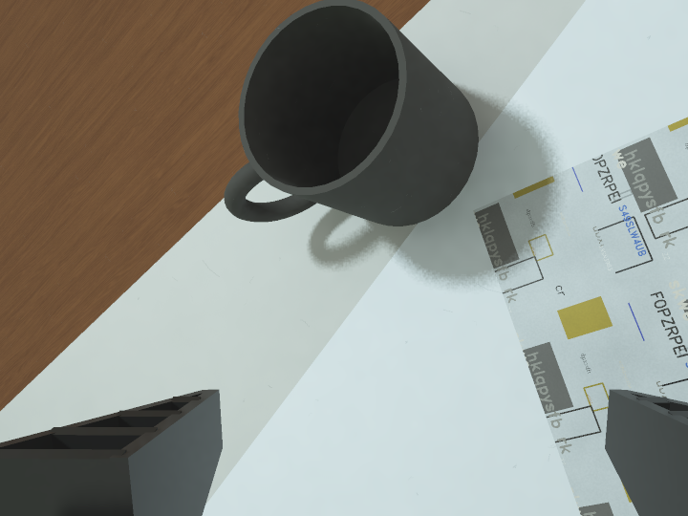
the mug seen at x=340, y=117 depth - 311 mm
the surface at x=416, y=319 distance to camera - 288 mm
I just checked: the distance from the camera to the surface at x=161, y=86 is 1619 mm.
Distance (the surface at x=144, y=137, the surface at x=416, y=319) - 1509 mm
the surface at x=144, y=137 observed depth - 1633 mm
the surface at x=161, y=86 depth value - 1619 mm
